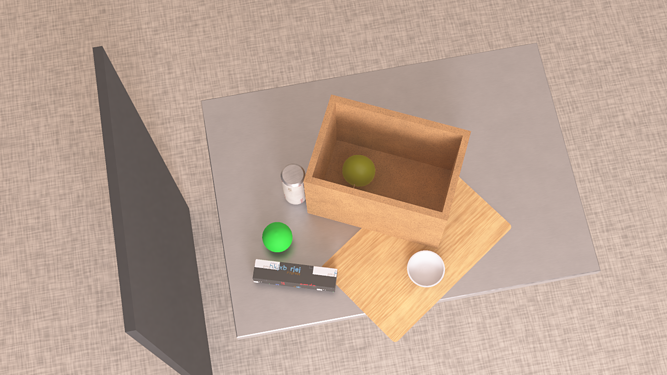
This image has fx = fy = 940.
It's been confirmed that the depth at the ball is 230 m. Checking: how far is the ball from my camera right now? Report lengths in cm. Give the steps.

230 m can't be right, so I'll go by the picture.
Actual size ~ 6.5 cm
Edges: (262, 236), (292, 236)
Size in pixels = 292 - 262 = 30 px
Distance = focal length * actual size / size in pixels = 940 * 6.5 / 30 = 203.7 cm
